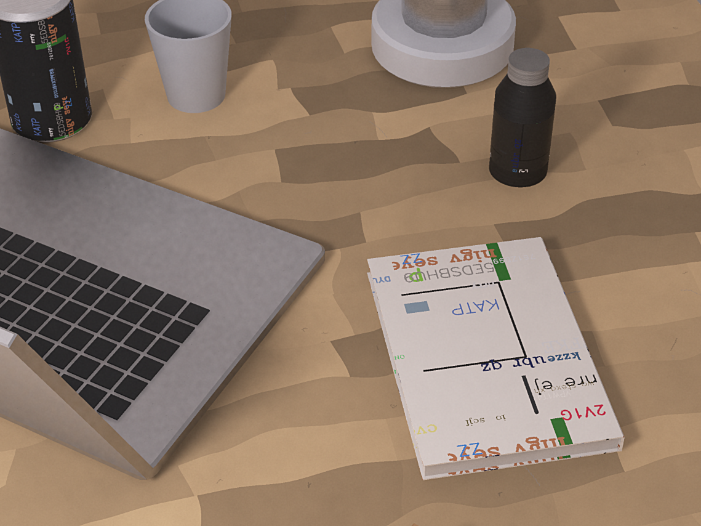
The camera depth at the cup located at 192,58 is 108.5 cm.
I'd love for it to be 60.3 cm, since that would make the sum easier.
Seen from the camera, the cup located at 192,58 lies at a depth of 108.5 cm.
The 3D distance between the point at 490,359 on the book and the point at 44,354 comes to 29.8 cm.
